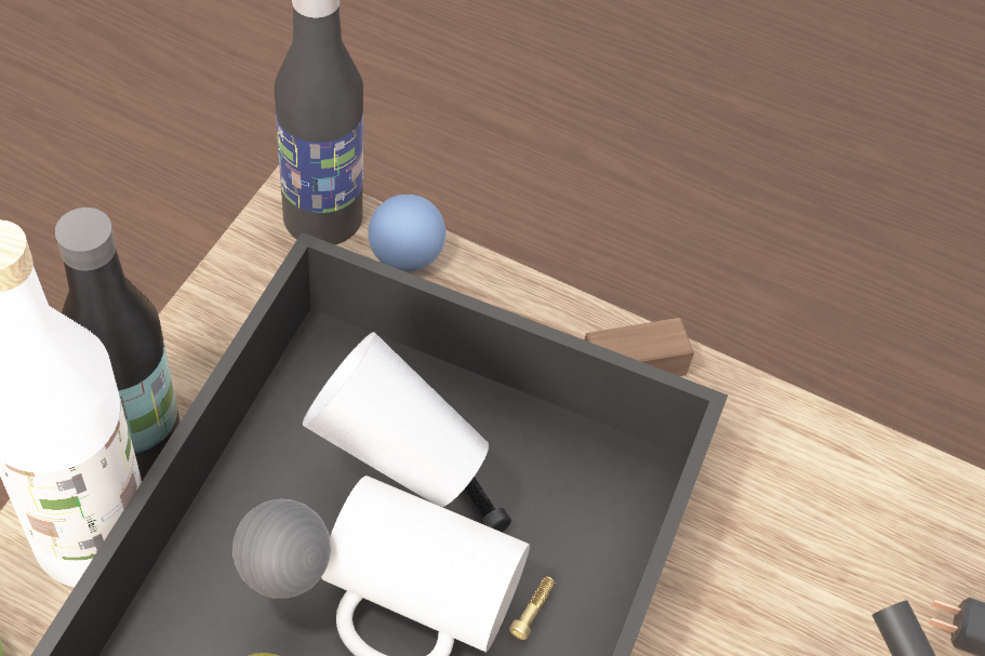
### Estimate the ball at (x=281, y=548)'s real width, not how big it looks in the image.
About 55 millimetres

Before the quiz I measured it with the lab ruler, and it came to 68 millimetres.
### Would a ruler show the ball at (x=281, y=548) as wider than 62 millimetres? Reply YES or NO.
YES

